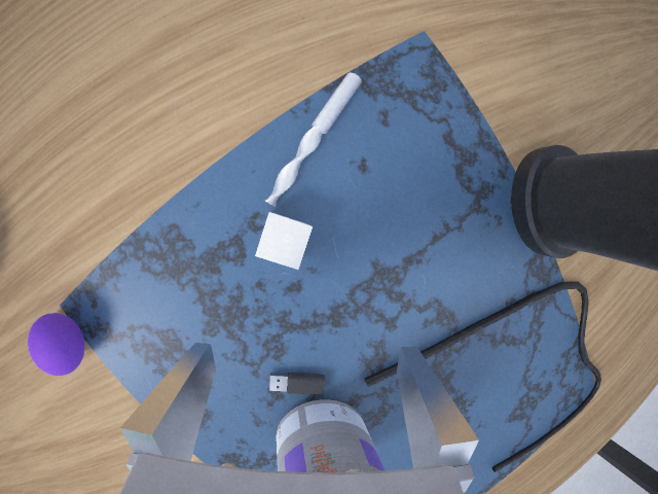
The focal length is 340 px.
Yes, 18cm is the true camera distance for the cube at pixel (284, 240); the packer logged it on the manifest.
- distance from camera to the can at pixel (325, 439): 17cm.
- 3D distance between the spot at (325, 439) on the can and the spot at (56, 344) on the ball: 17cm.
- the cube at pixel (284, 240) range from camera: 18cm.
